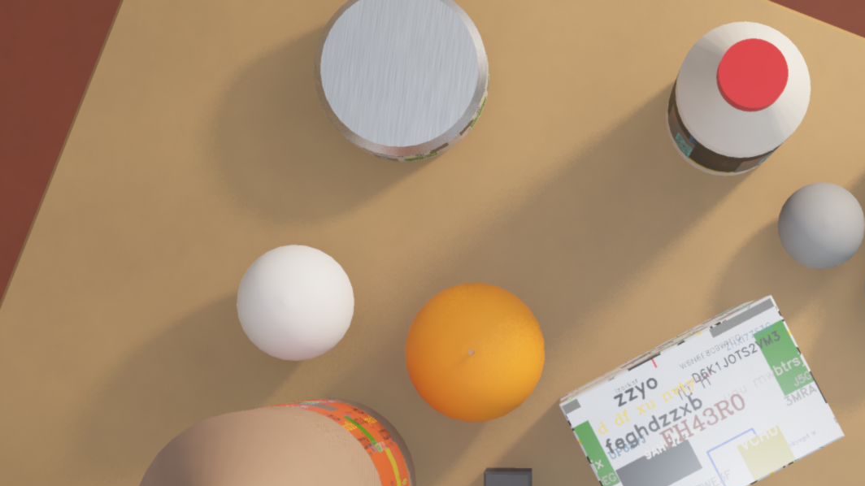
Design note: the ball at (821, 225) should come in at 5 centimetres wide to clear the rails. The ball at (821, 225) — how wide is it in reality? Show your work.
Depth ≈ 88.9 cm
Edge pixels: (790, 256), (852, 195)
Span in pixels = √((852 − 790)² + (256 − 195)²) = 87 px
Focal length ≈ 1830 px
Physical span = depth × span in pixels ÷ focal length = 88.9 × 87 ÷ 1830 = 4.2 cm
